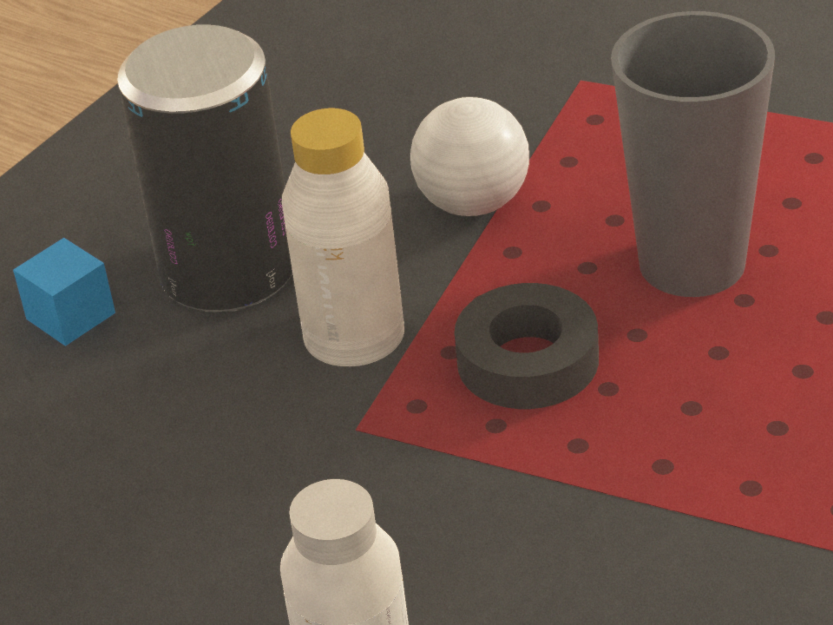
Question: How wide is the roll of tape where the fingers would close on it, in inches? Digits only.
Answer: 2.4

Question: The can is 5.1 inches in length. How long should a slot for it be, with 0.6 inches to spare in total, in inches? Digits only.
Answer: 5.7

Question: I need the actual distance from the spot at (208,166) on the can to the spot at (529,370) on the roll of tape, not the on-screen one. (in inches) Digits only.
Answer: 6.4

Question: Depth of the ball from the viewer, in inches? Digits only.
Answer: 37.2

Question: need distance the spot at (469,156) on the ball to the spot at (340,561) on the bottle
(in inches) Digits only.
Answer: 11.1

